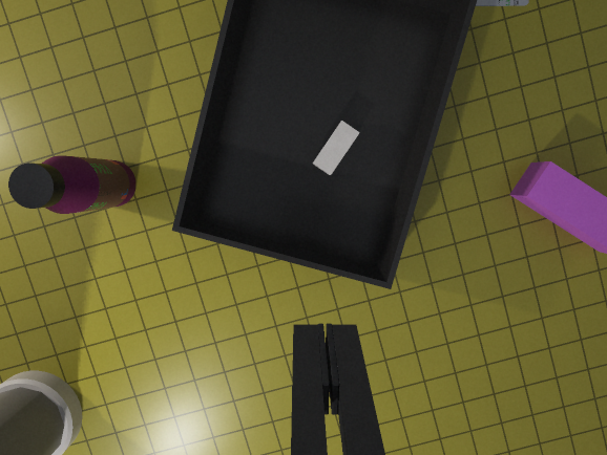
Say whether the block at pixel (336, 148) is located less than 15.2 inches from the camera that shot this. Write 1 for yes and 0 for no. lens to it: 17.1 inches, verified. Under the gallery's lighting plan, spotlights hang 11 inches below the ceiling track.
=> 0
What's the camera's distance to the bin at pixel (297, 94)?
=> 17.7 inches
